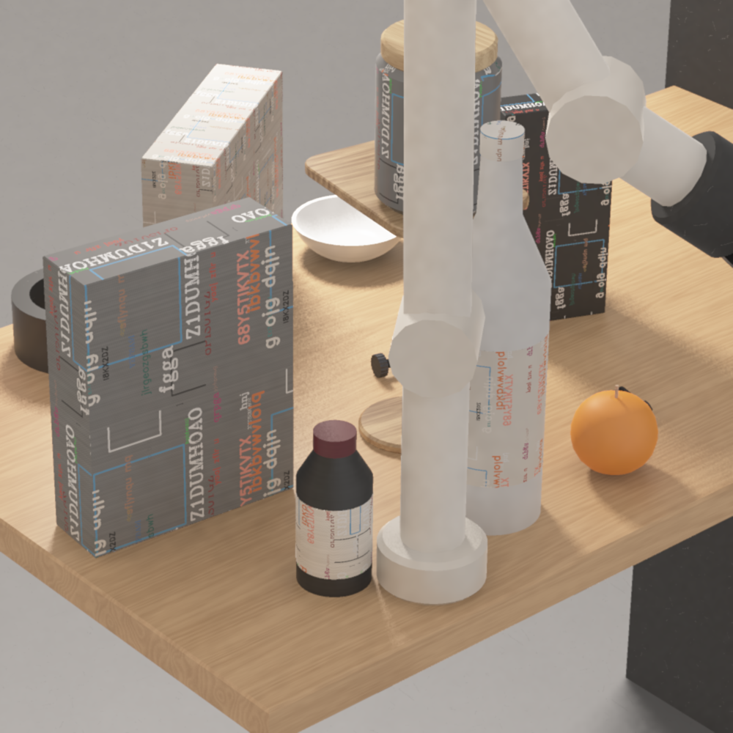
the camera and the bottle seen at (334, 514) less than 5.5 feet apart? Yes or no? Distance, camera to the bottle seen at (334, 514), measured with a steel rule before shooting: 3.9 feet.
yes

